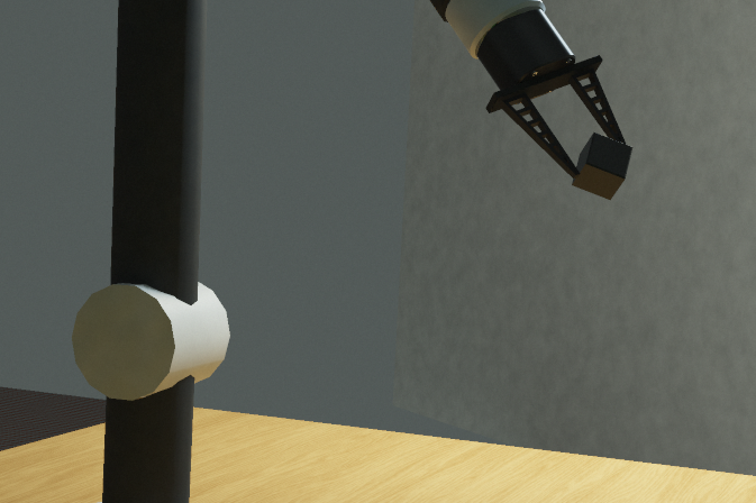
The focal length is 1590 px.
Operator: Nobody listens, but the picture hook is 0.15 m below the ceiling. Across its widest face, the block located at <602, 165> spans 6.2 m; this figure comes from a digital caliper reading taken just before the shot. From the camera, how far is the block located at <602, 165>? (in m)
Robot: Around 1.21 m.
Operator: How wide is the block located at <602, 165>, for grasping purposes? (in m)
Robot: About 0.04 m, going by the photo. Is 6.2 m a typo?
